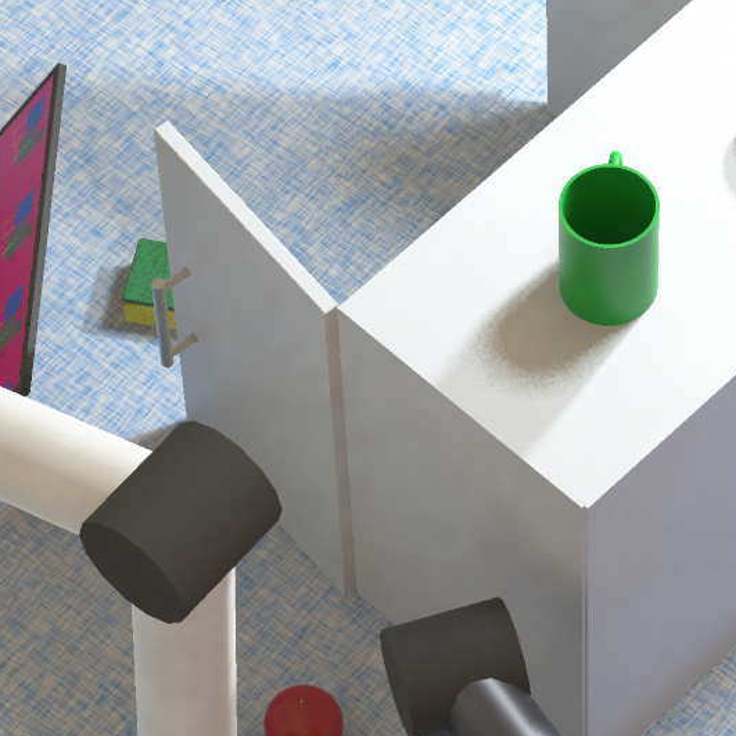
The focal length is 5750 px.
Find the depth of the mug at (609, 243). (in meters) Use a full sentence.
The z-distance from the camera to the mug at (609, 243) is 4.53 meters.

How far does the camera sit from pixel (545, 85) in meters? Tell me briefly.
Measured from the camera, pixel (545, 85) is 5.17 meters away.

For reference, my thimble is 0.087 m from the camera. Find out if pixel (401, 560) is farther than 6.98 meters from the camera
No.

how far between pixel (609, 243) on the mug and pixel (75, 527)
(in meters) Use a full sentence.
A string stretched from pixel (609, 243) on the mug to pixel (75, 527) would measure 0.56 meters.

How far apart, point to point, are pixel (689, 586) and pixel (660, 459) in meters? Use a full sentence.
Measured in 3D, the distance from pixel (689, 586) to pixel (660, 459) is 0.25 meters.

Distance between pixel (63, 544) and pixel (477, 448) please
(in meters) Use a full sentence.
A straight line from pixel (63, 544) to pixel (477, 448) would be 0.57 meters long.

